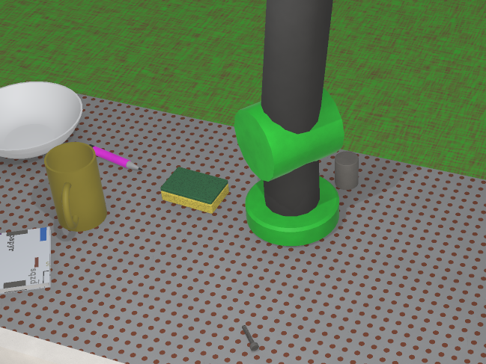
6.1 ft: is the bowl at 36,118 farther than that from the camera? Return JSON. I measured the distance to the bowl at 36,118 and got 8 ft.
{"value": true}
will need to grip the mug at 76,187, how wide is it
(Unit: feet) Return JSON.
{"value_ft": 0.3}
